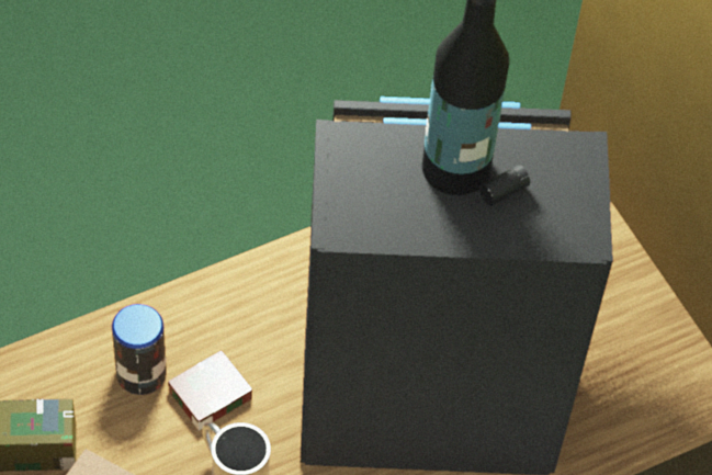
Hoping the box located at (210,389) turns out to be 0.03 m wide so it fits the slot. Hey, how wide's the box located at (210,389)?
Close to 0.09 m.
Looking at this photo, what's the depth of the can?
Somewhere near 2.6 m.
